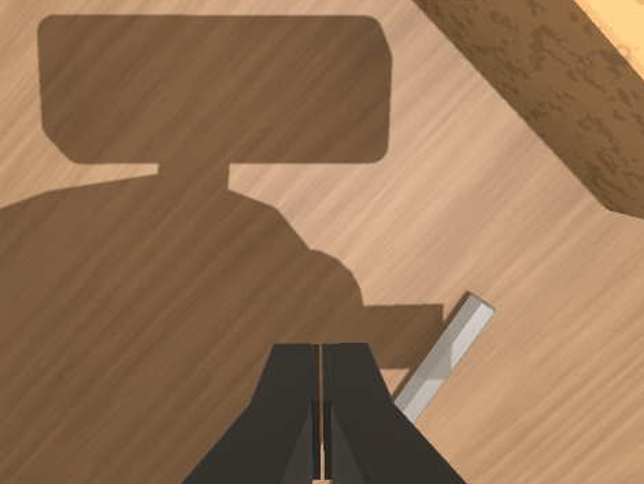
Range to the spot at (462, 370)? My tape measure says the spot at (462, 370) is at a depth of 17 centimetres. The spot at (462, 370) sits 17 centimetres from the camera.
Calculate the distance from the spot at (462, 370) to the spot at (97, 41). A string stretched from the spot at (462, 370) to the spot at (97, 41) would measure 14.4 centimetres.
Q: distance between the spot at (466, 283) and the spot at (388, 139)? The direct distance between the spot at (466, 283) and the spot at (388, 139) works out to 5 centimetres.
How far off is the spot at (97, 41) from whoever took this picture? The spot at (97, 41) is at a depth of 14.5 centimetres.
